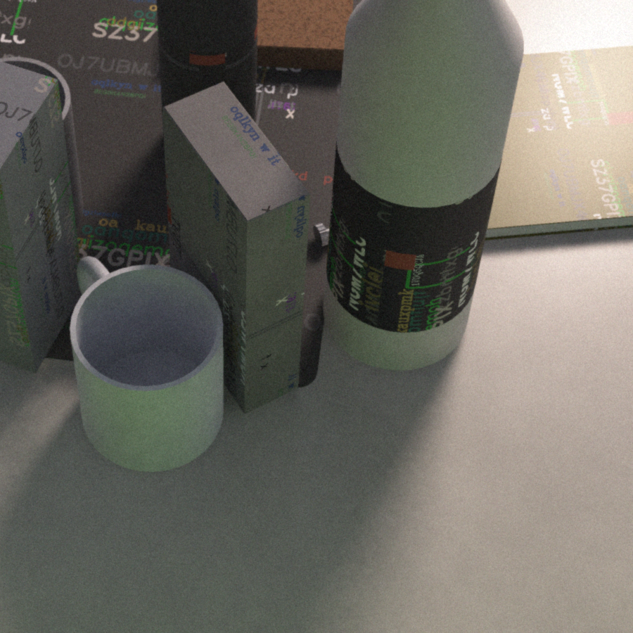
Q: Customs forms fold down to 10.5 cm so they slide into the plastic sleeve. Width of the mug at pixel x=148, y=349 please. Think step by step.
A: Depth ≈ 89.7 cm
Edges: (74, 364), (222, 364)
Apparent size = 222 − 74 = 148 px
Focal length ≈ 1660 px
True size = depth × apparent size / focal length = 89.7 × 148 / 1660 = 8.0 cm
